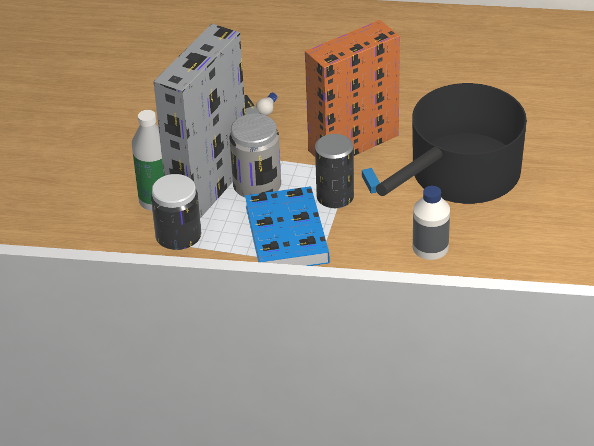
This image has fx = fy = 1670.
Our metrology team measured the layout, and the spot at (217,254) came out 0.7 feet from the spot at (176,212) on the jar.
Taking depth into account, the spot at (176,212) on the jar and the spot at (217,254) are 0.7 feet apart.
